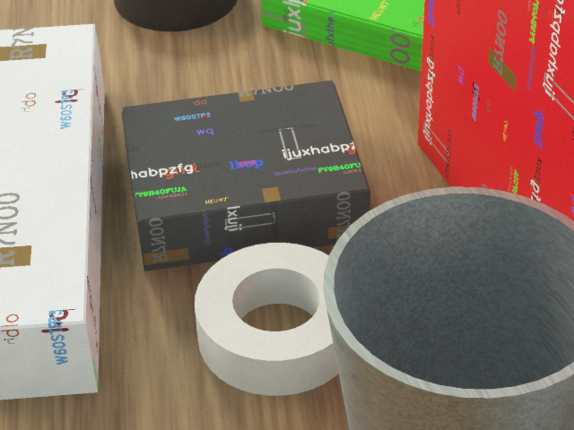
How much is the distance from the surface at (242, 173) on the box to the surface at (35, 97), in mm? 94 mm
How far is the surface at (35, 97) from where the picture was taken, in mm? 579 mm
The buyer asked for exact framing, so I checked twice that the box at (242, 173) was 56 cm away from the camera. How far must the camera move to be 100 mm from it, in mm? 460 mm
